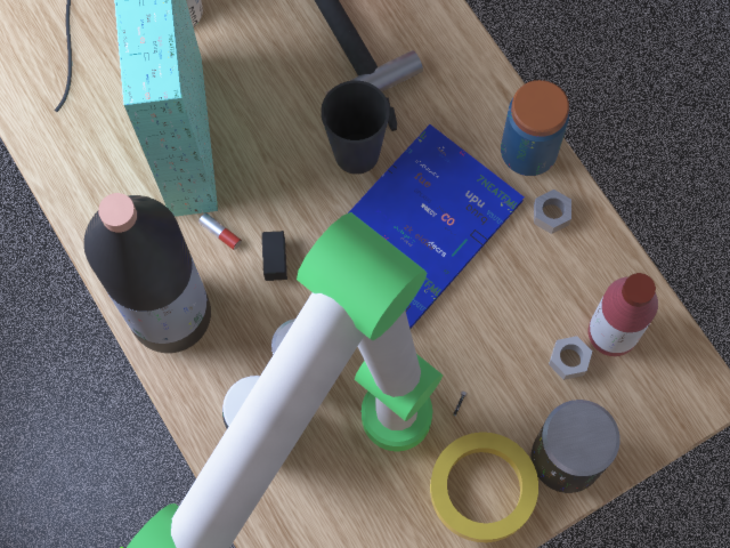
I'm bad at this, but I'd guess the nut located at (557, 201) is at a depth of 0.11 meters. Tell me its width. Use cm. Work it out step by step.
Distance ≈ 145.4 cm
Edges: (534, 211), (570, 211)
Size in pixels = 570 − 534 = 36 px
Focal length ≈ 1350 px
Actual size = distance × size in pixels ÷ focal length = 145.4 × 36 ÷ 1350 = 3.9 cm
